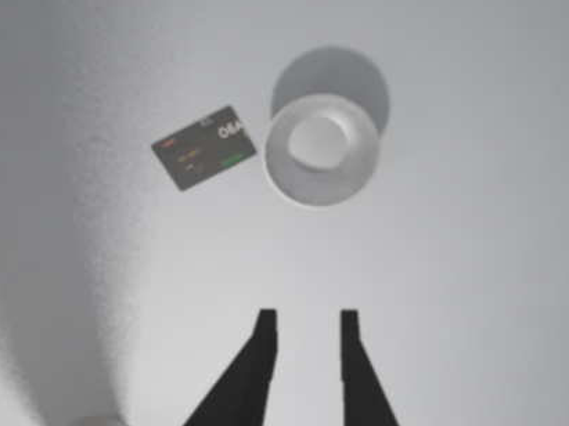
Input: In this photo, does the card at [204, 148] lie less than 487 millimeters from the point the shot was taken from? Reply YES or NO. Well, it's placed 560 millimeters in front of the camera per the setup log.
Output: NO.
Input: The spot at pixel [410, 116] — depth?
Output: Around 554 millimeters.
